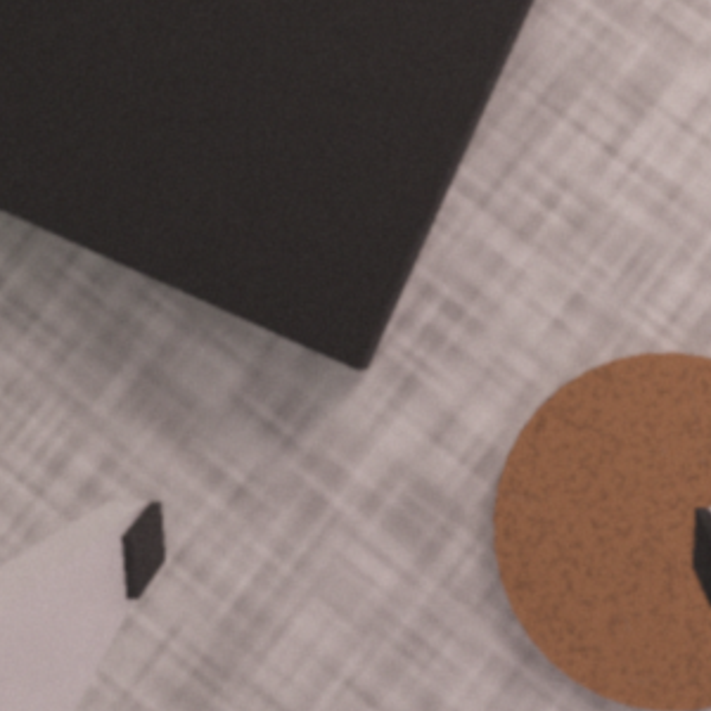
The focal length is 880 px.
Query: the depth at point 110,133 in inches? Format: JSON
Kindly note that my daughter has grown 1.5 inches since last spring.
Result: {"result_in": 9.1}
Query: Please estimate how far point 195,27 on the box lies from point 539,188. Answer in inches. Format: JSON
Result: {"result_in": 4}
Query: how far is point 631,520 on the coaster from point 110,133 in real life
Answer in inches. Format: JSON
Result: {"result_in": 6.7}
